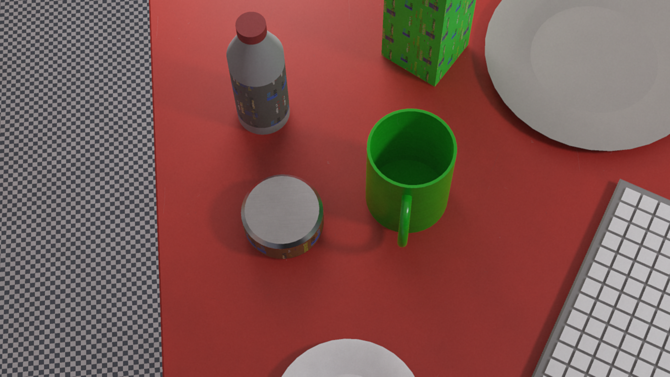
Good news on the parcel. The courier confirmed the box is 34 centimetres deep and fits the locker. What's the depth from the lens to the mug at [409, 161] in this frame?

113.2 centimetres

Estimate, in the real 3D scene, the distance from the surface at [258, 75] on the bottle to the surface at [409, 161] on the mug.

19.8 centimetres

